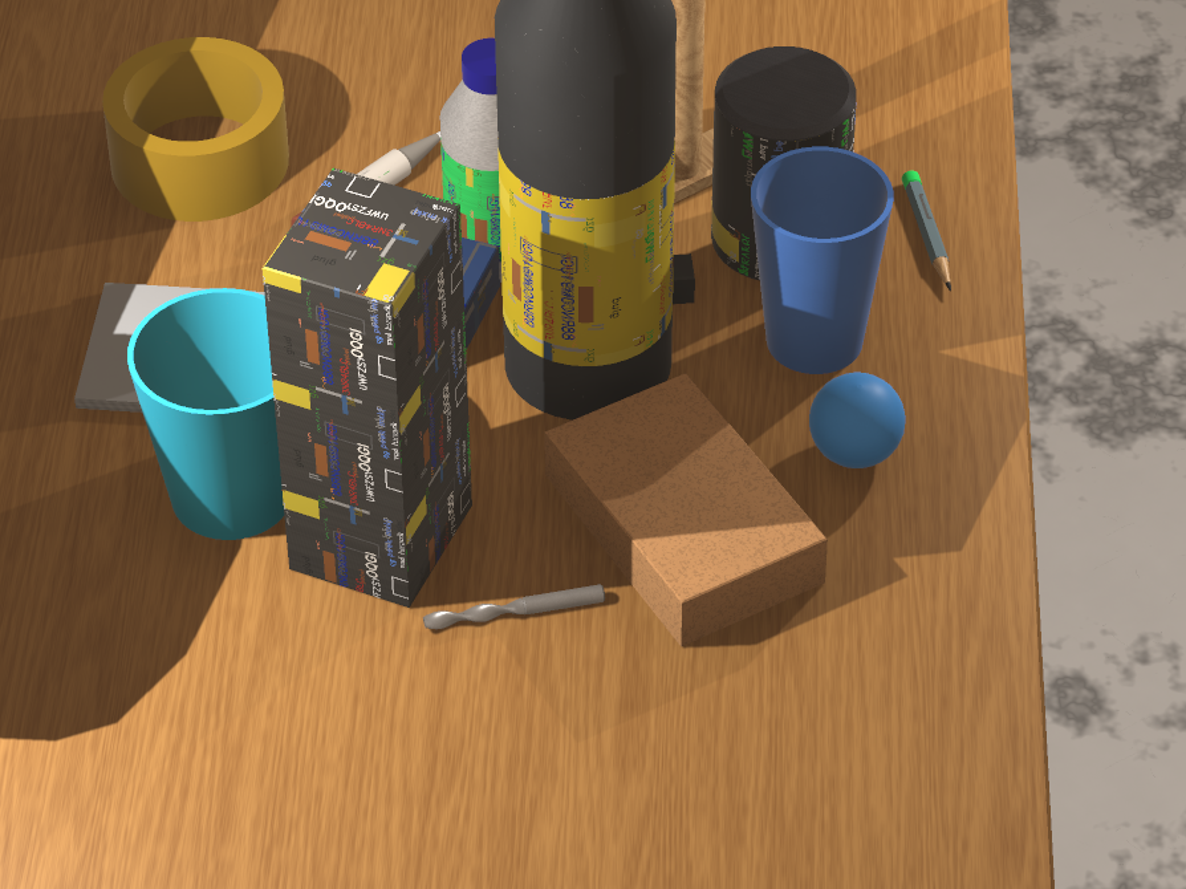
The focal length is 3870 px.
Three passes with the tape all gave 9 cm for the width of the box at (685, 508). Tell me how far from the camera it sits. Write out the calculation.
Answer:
Physical size: about 9.0 cm (from the question)
Edge pixels: (615, 562), (754, 452)
Apparent size = sqrt((754 - 615)^2 + (562 - 452)^2) = 177 px
Distance = focal length * physical size / apparent size = 3870 * 9.0 / 177 = 196.8 cm
